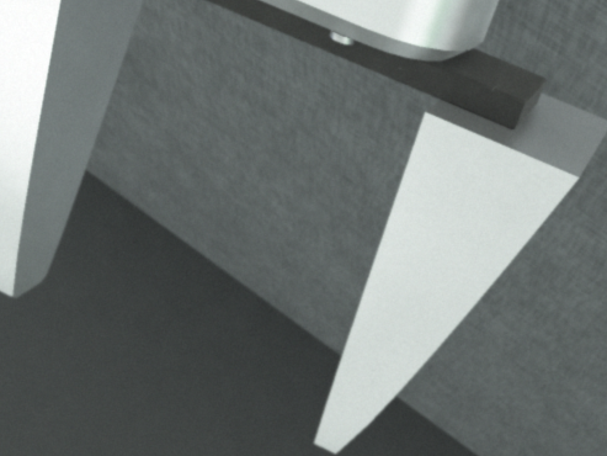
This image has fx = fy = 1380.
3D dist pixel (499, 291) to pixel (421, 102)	17.2 cm
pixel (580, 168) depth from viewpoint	24.5 cm
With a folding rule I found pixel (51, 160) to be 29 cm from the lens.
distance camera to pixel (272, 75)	59.5 cm
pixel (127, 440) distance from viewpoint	108.4 cm
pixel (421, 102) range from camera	50.5 cm
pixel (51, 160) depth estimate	29 cm
